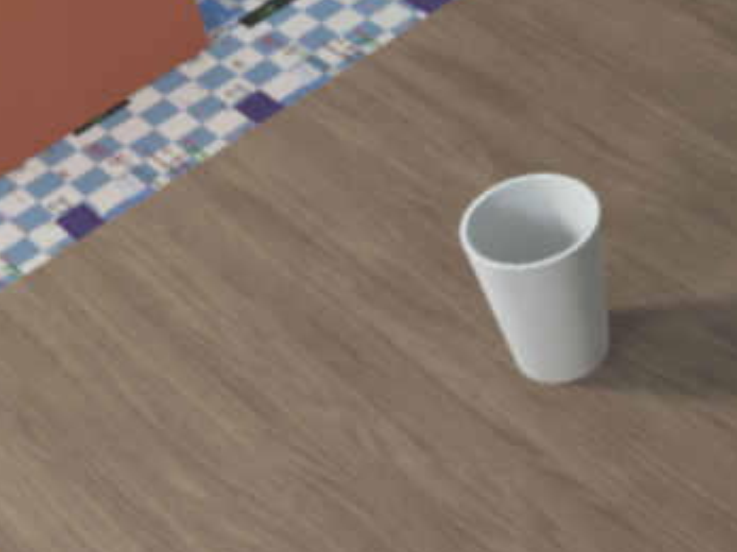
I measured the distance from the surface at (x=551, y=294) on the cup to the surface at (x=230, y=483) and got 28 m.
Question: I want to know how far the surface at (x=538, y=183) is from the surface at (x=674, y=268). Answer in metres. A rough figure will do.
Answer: ~0.1 m

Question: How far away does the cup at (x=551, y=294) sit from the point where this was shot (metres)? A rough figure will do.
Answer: 1.4 m, roughly.

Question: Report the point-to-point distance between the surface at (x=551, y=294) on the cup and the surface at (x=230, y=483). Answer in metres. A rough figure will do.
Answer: Roughly 0.2 m. The 28 m figure must have the wrong number or unit.

